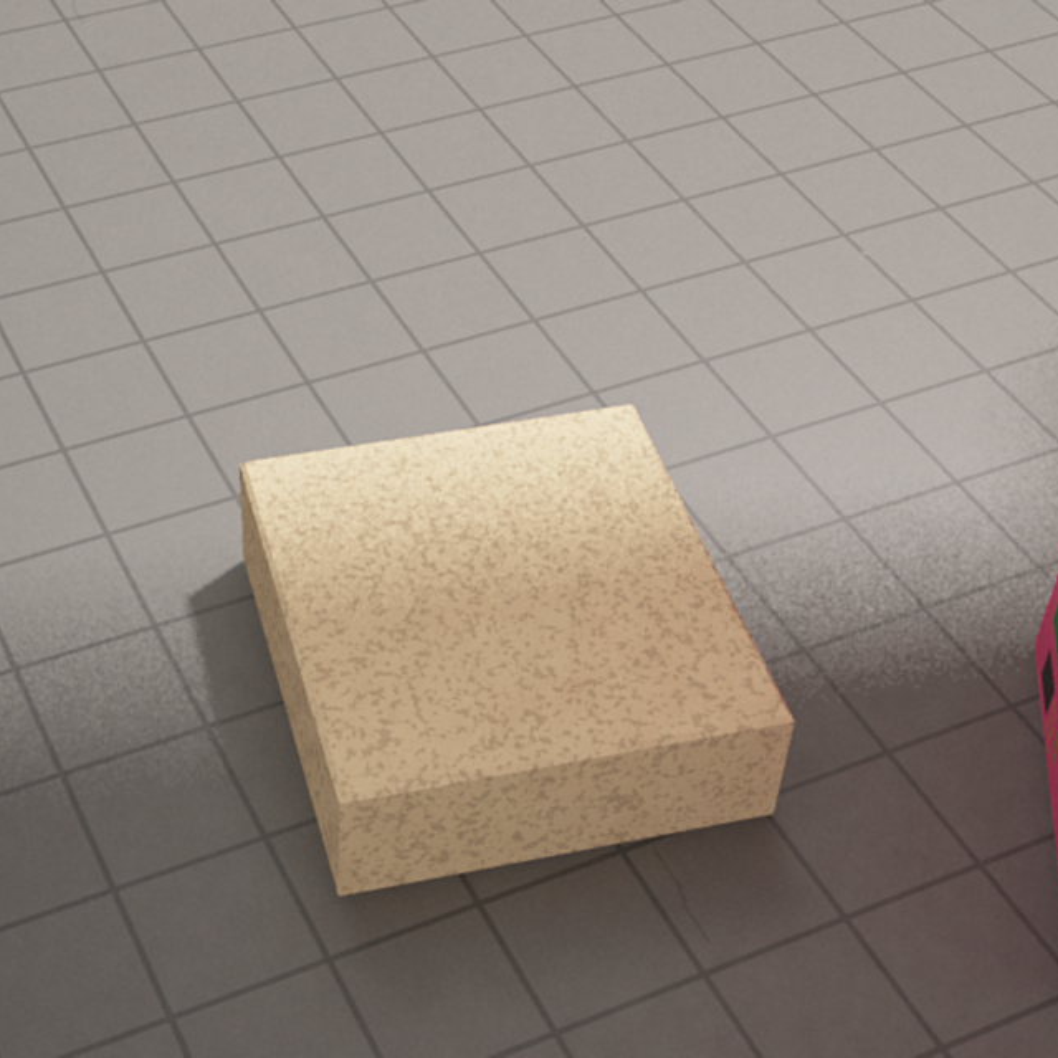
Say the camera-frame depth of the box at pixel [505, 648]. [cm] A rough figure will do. Approximately 30 centimetres.
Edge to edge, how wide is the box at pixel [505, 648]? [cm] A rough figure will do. Maybe 7 centimetres.
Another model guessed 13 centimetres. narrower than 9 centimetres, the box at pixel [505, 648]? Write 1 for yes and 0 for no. 1
